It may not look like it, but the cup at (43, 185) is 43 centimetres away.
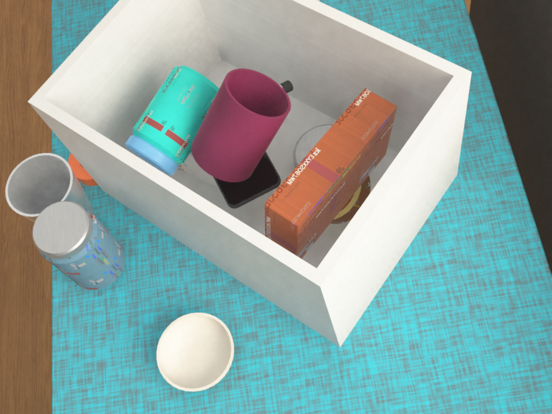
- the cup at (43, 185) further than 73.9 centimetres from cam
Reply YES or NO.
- NO
